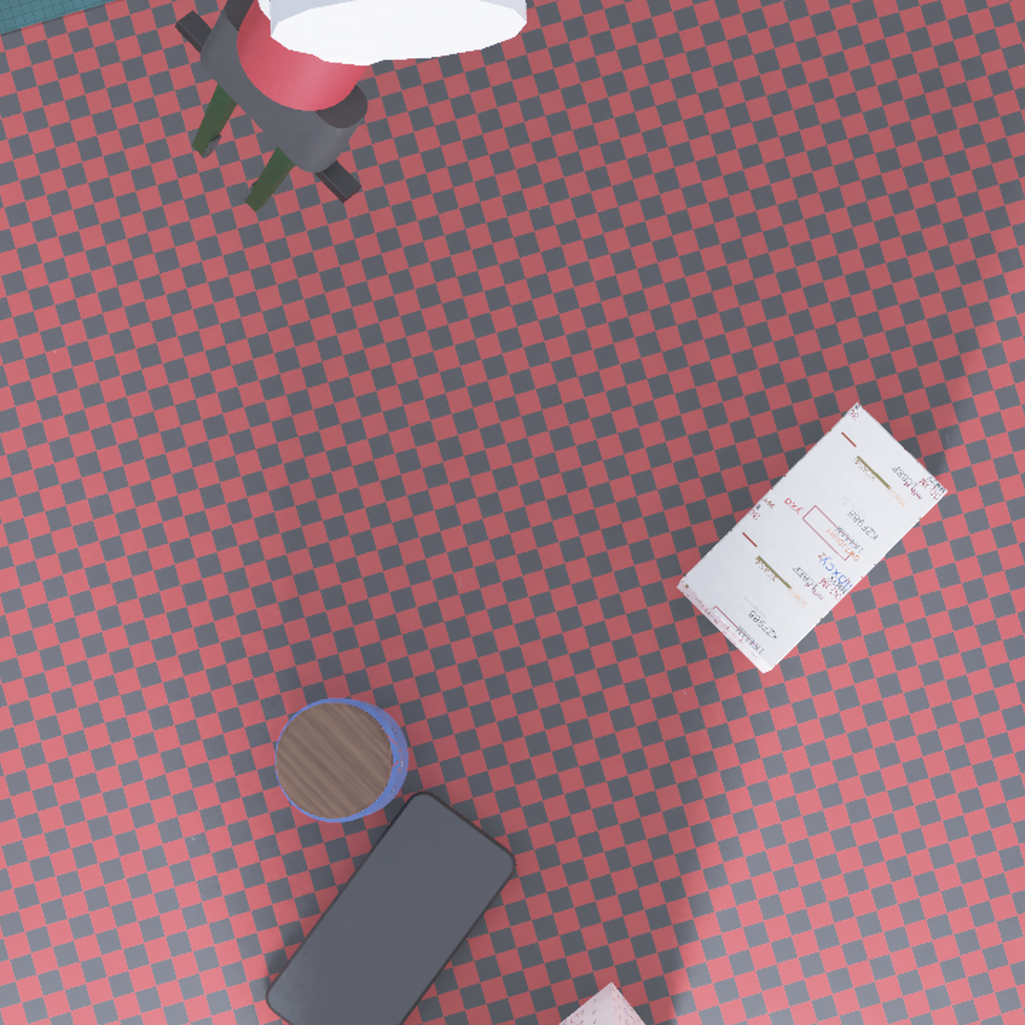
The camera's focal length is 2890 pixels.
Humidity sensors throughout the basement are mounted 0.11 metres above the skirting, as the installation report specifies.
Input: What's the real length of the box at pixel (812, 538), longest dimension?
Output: 0.13 metres
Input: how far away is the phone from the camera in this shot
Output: 1.51 metres
